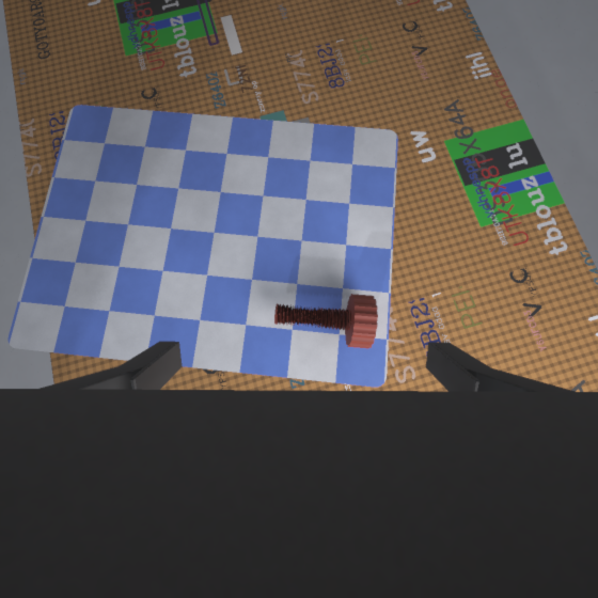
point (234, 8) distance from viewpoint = 32.3 centimetres
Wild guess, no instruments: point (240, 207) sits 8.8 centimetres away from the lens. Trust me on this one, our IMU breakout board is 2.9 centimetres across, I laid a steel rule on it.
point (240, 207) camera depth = 28.1 centimetres
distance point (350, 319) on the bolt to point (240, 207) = 16.8 centimetres
